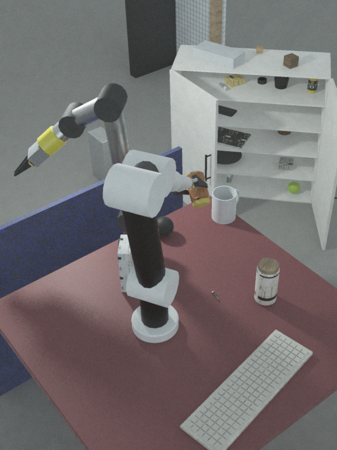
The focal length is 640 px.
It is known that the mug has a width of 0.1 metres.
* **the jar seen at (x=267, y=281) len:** 0.19 metres
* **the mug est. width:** 0.1 metres
